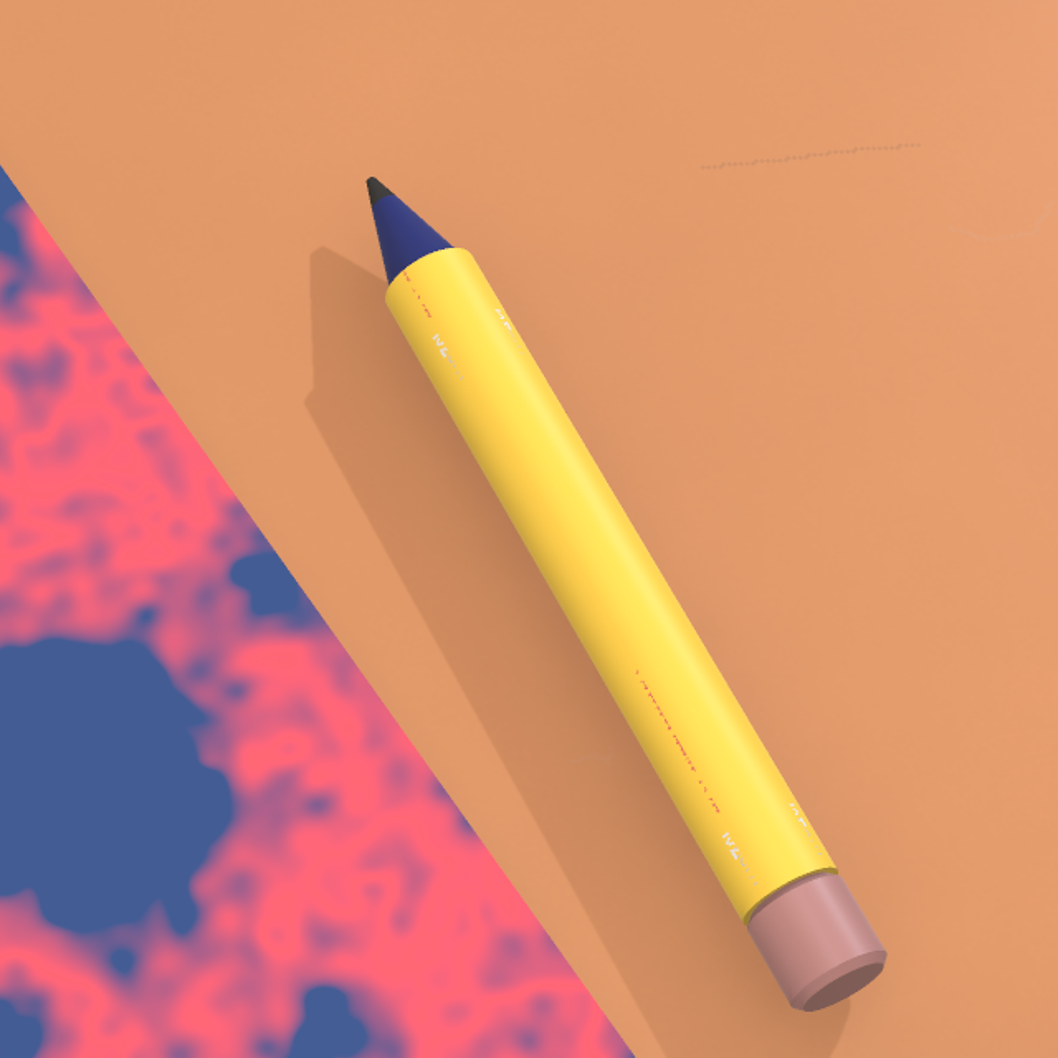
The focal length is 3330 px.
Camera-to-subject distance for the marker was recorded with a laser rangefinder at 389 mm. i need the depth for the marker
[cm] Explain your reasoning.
Distance ~ 38.9 cm (from the question)
No estimate is needed, so the answer is 38.9 cm.
